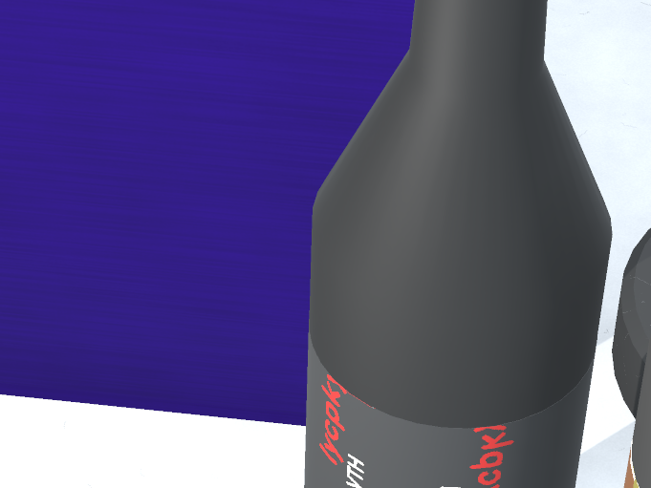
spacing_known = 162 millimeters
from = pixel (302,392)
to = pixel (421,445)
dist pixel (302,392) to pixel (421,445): 162 millimeters
